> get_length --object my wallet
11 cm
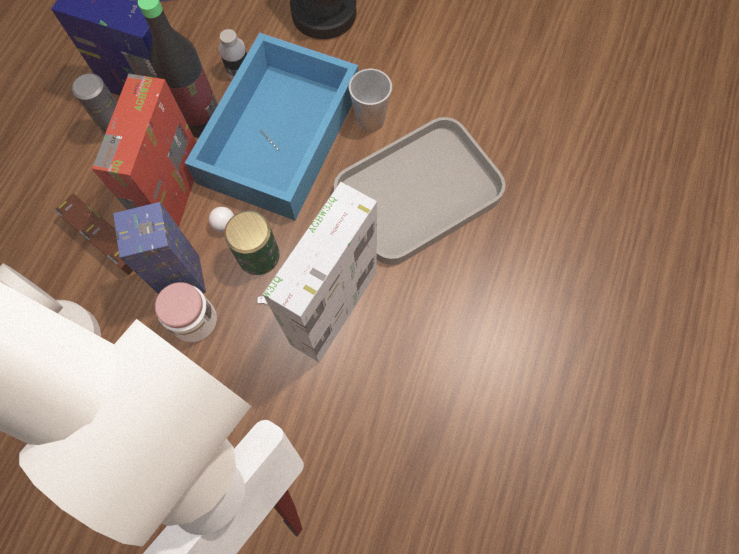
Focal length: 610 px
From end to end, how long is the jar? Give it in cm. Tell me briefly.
10.8cm end to end.
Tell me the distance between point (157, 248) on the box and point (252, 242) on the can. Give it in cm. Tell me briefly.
Around 15.7cm, point to point.
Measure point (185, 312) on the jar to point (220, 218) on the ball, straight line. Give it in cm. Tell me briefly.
approx 19.3cm
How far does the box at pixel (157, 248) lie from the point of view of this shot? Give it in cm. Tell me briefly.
Close to 86cm.
